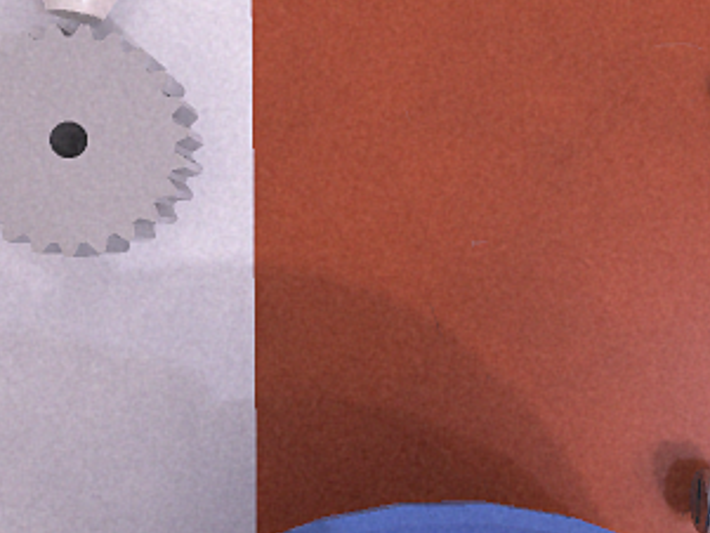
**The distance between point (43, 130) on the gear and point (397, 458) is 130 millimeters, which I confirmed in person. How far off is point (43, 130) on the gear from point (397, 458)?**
130 millimeters

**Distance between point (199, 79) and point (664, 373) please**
158 millimeters

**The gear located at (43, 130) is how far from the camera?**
279 millimeters

